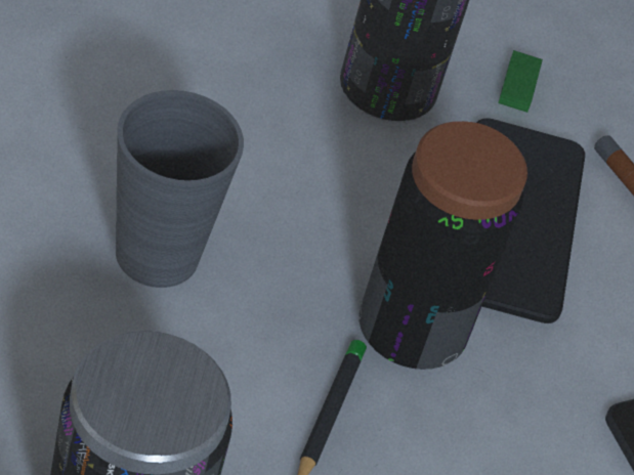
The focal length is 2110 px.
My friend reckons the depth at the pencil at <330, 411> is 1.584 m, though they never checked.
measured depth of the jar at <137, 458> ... 1.029 m.
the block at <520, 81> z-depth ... 1.407 m.
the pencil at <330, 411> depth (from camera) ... 1.205 m.
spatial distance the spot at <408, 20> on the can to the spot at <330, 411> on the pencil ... 0.257 m.
